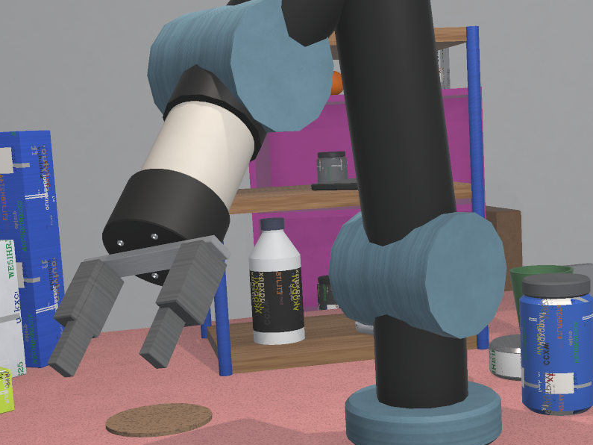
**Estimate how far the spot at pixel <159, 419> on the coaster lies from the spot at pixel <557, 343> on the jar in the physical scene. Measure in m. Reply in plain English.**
From the spot at pixel <557, 343> on the jar to the spot at pixel <159, 419> on the coaster it is 0.385 m.

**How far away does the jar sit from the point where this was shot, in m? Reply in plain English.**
The jar sits 0.921 m from the camera.

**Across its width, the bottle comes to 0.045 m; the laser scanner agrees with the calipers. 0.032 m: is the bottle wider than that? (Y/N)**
Y

